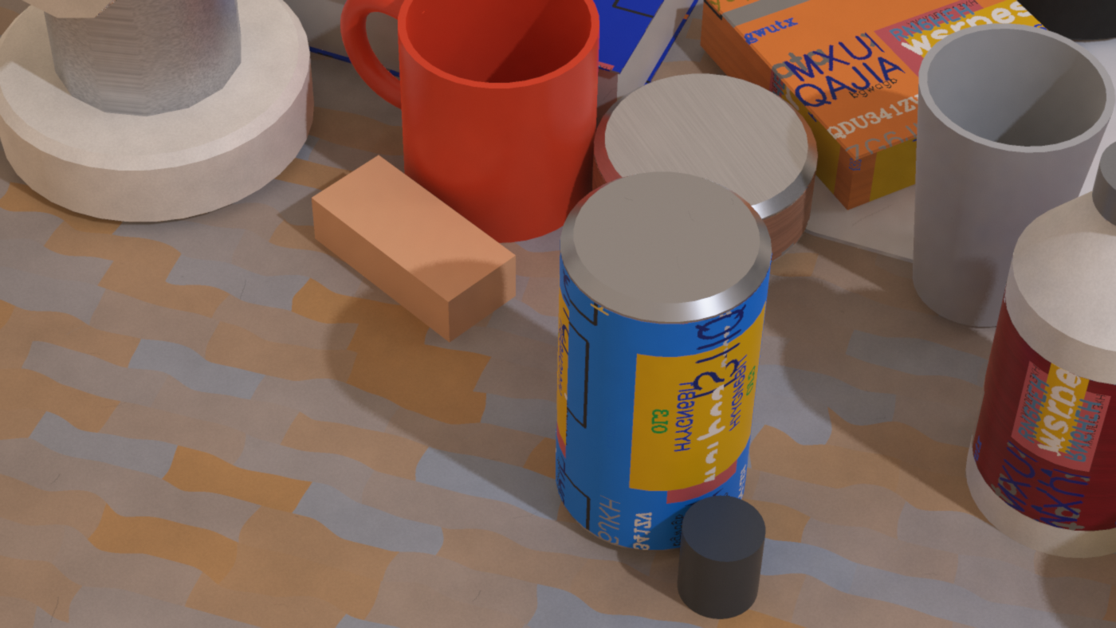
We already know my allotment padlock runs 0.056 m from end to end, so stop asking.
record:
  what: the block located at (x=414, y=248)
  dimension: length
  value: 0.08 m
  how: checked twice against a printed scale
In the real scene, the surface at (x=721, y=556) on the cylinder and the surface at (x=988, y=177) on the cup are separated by 0.164 m, point to point.
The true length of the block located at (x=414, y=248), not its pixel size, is 0.08 m.
